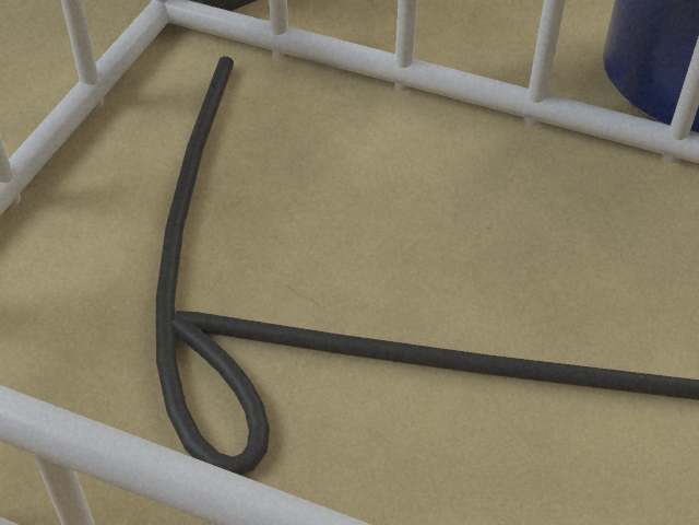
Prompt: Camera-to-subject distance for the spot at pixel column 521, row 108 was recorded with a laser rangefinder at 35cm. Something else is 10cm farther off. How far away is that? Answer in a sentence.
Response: That comes to 45cm.

